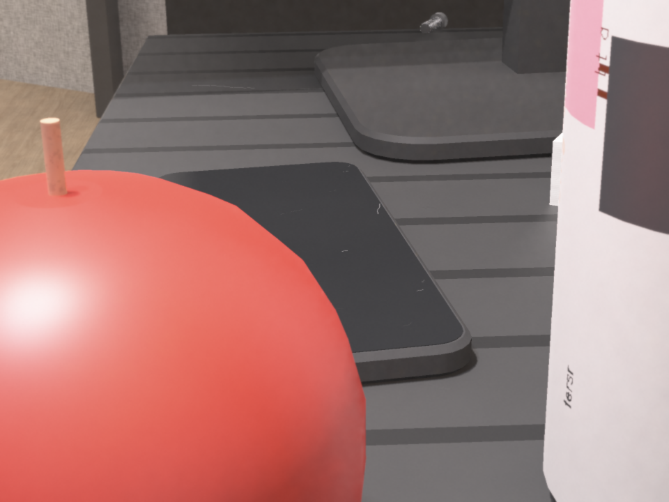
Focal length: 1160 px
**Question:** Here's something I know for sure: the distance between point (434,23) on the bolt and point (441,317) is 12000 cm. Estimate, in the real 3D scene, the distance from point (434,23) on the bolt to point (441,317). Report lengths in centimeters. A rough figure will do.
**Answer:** 12000 cm can't be right. It looks like about 39 cm.

